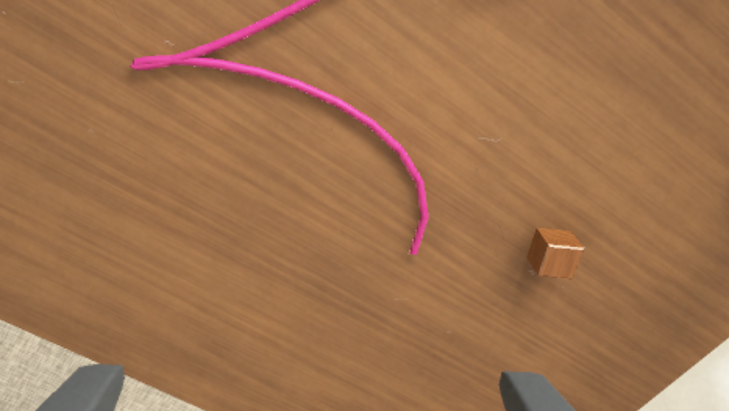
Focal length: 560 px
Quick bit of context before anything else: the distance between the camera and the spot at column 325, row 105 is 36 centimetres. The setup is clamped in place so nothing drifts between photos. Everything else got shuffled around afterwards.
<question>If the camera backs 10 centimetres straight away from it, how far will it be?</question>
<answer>46 centimetres.</answer>
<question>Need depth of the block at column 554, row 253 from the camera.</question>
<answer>39.4 centimetres.</answer>
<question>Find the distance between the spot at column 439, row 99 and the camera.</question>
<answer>36.4 centimetres.</answer>
